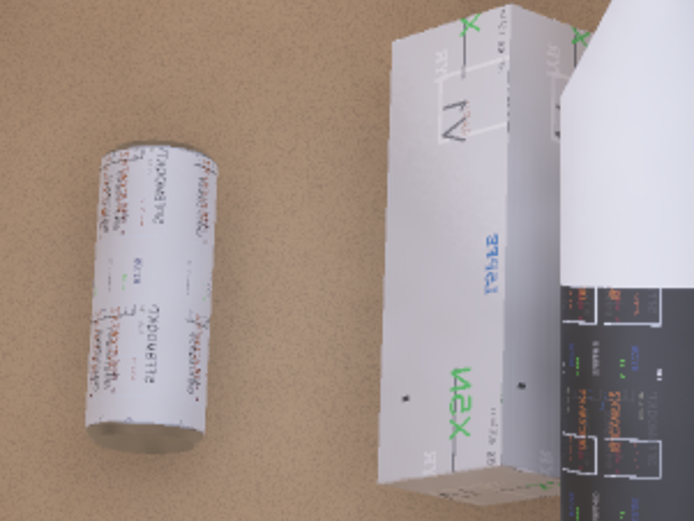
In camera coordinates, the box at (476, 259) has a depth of 120 cm.
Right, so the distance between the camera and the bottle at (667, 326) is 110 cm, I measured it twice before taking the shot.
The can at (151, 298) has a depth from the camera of 120 cm.
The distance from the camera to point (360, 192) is 127 cm.
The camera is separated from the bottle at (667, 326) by 110 cm.
